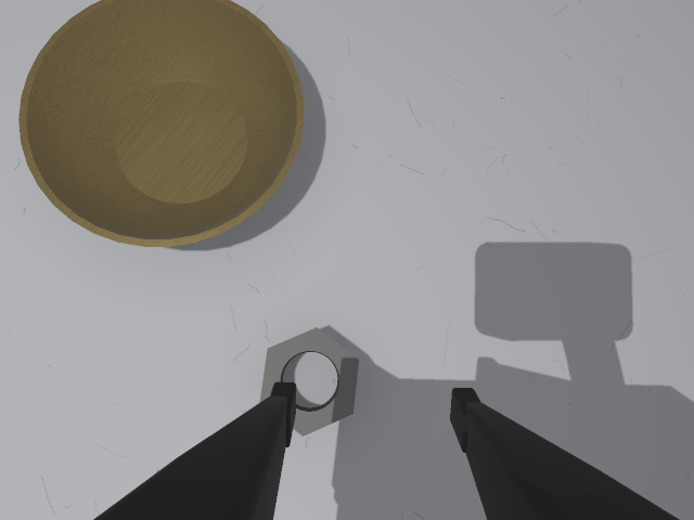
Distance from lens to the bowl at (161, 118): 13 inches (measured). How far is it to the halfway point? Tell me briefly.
That would be 6.5 inches.
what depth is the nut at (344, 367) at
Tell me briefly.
The depth is 11.4 inches.
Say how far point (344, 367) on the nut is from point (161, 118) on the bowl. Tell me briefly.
It comes to 7.2 inches.
